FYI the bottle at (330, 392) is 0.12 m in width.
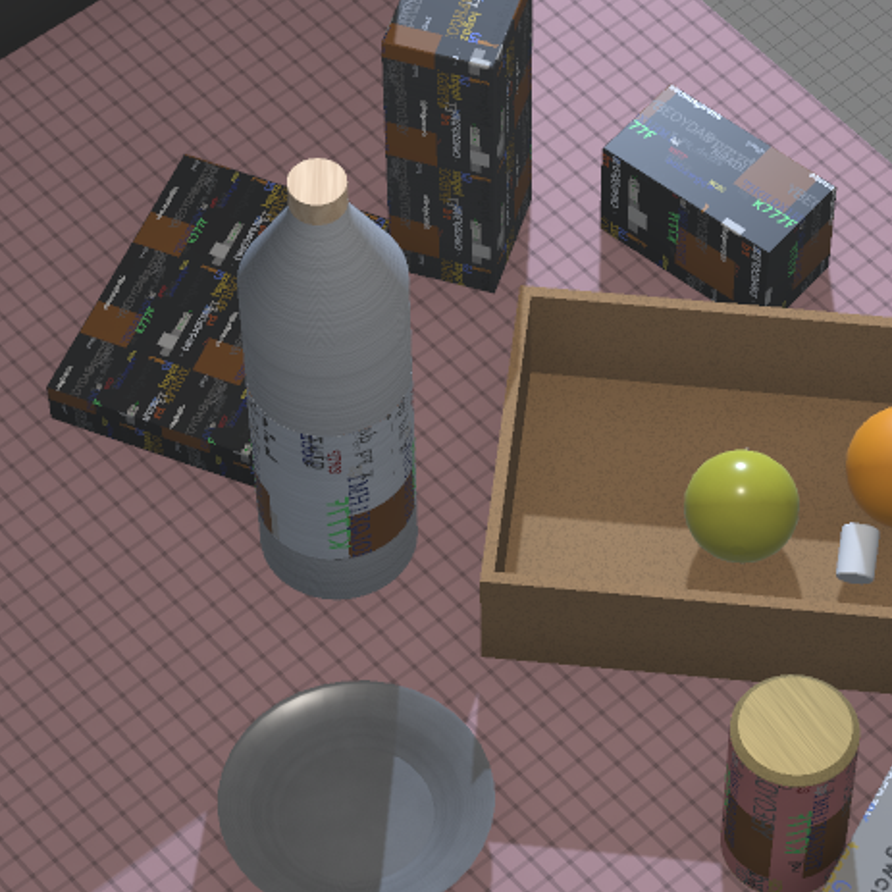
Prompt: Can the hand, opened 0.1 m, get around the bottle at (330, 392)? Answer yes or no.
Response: No.

